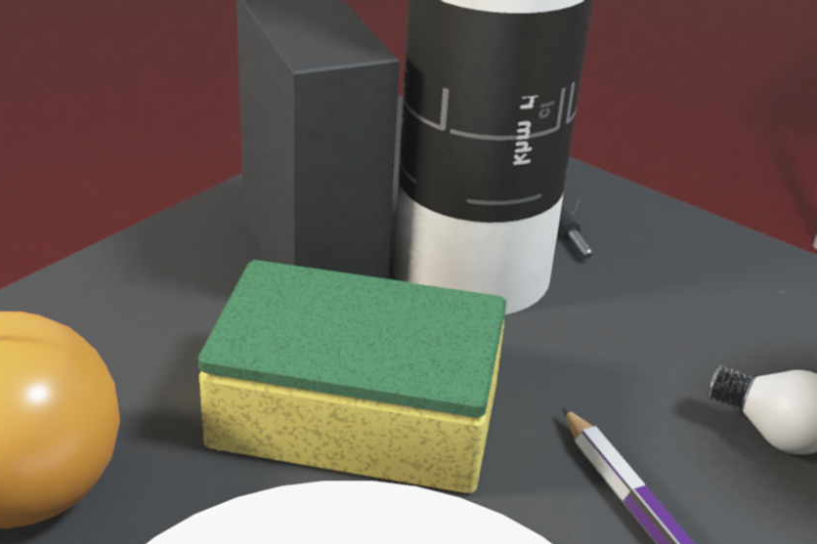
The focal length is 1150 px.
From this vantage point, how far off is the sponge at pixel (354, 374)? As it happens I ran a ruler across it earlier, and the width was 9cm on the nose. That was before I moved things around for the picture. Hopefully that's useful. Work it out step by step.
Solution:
True size ≈ 9.0 cm (your figure)
Edge pixels: (204, 345), (493, 396)
Apparent size = √((493 - 204)² + (396 - 345)²) = 293 px
Depth = focal length · true size / apparent size = 1150 · 9.0 / 293 = 35.3 cm
